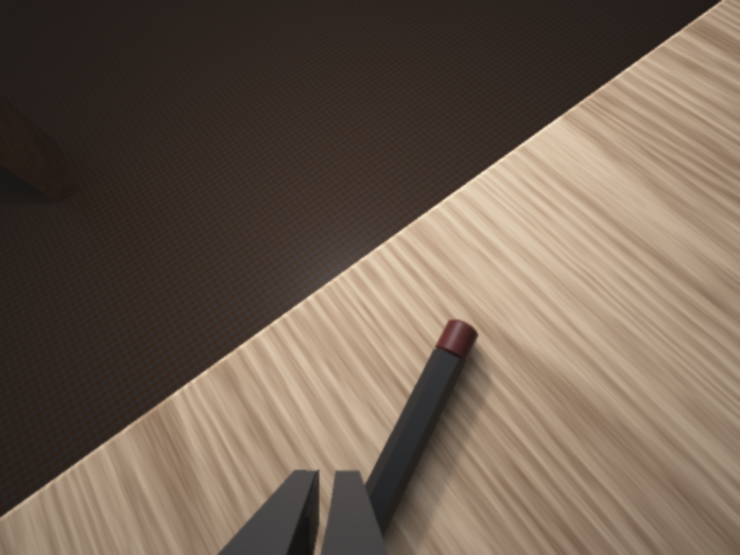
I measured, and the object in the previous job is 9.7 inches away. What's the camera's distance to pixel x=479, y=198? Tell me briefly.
About 5.6 inches from the camera.
